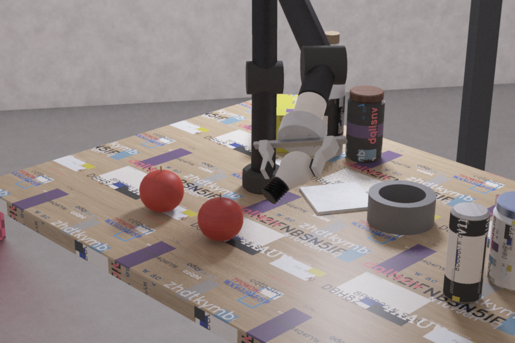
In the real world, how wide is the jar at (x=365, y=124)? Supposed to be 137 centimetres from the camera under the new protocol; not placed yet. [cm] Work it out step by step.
Distance from the camera ≈ 184.4 cm
Endpoints: (346, 123), (383, 125)
Span in the image = √((383 - 346)² + (125 - 123)²) = 37 px
Focal length ≈ 1010 px
True span = distance from the camera × span in the image / focal length = 184.4 × 37 / 1010 = 6.8 cm
